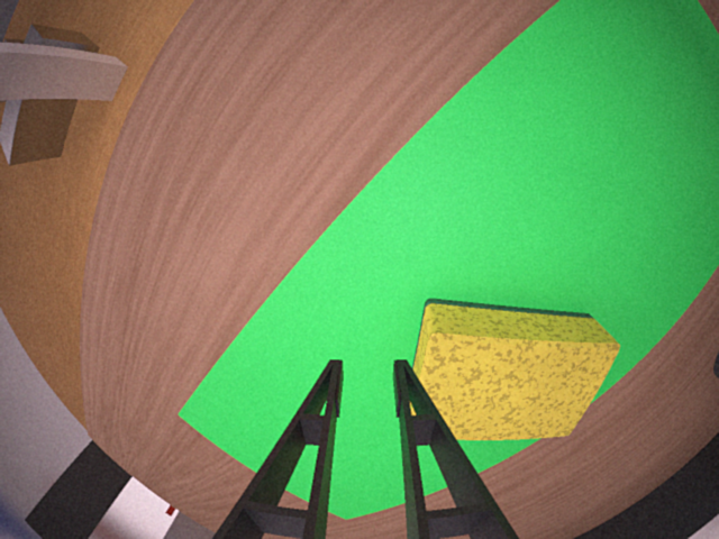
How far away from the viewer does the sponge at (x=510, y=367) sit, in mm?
123 mm.
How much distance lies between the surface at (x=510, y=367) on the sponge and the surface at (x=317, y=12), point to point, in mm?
Close to 206 mm.
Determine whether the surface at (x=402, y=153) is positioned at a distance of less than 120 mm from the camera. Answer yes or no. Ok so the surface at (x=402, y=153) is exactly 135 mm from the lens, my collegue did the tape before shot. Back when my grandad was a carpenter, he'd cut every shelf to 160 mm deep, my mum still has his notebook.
No.
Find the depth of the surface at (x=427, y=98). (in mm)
It's 125 mm away.
